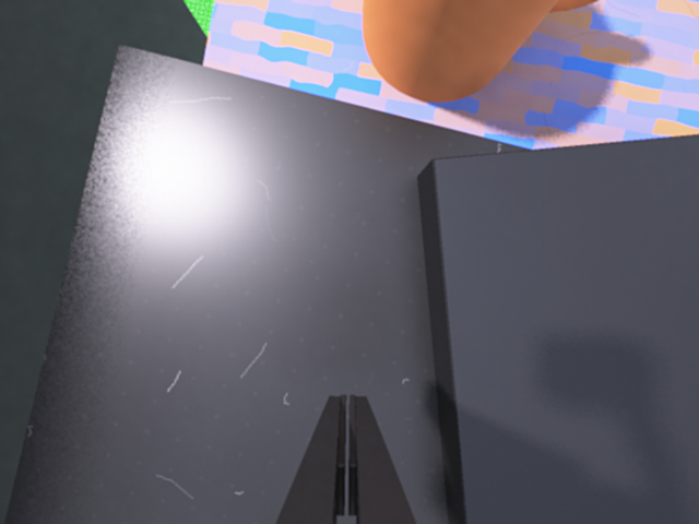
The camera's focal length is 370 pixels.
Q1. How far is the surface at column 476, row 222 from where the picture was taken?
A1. 162 millimeters

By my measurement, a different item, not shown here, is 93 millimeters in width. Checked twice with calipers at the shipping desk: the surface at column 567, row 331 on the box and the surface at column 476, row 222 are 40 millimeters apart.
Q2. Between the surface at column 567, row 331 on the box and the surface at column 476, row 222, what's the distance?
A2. 40 millimeters

